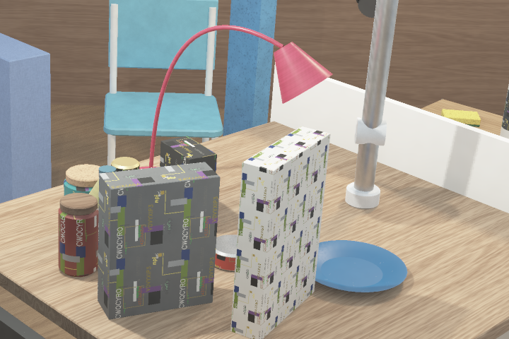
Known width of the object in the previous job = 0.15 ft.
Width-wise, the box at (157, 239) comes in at 0.6 ft.
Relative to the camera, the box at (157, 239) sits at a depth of 5.4 ft.
